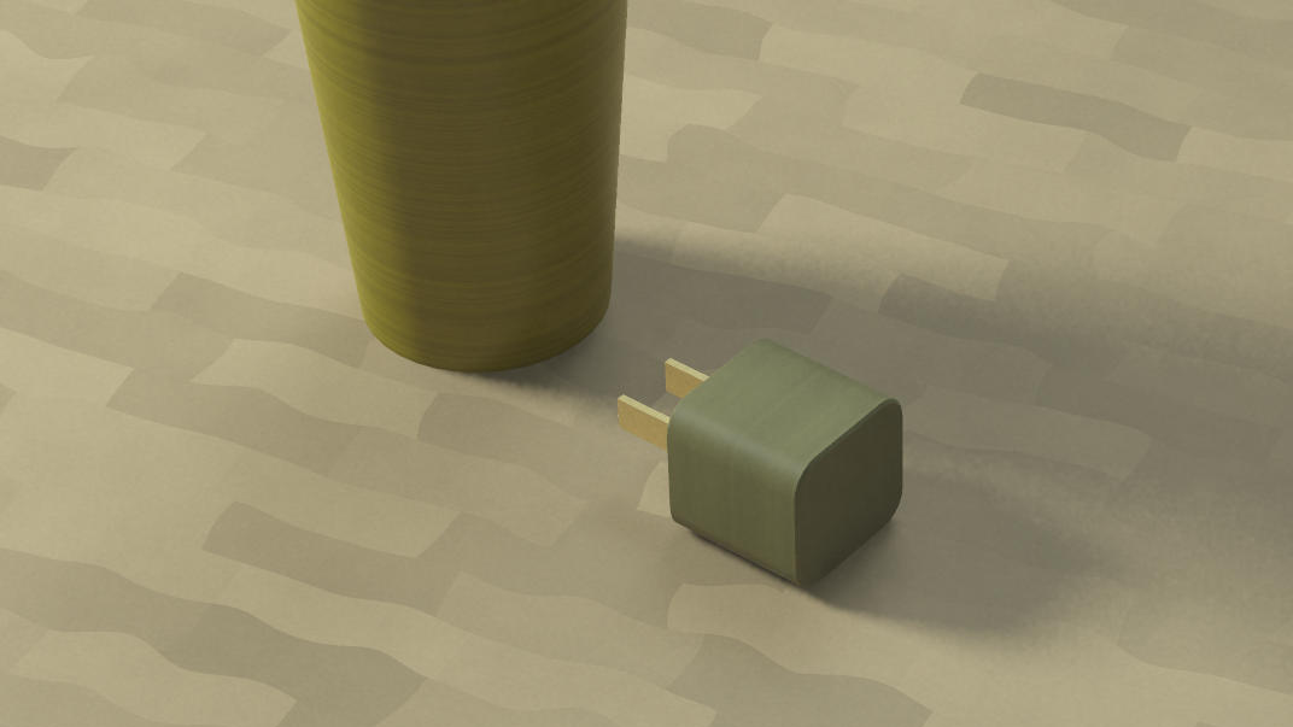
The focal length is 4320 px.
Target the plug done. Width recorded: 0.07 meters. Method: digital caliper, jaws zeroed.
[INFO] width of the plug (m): 0.07
